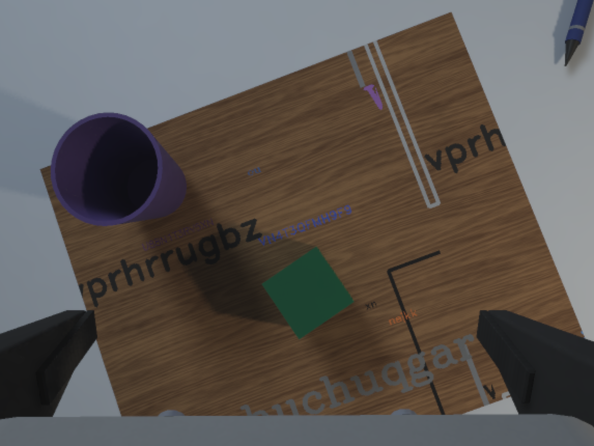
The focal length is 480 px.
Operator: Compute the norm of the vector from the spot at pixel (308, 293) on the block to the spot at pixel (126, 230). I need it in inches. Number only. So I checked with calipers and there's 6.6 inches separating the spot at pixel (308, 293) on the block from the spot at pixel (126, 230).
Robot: 6.6
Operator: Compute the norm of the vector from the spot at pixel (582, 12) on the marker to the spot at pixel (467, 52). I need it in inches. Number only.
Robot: 3.6
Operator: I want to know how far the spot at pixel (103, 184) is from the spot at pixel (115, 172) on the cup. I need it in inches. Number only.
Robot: 0.7
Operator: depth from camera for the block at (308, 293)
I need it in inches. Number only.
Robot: 13.7
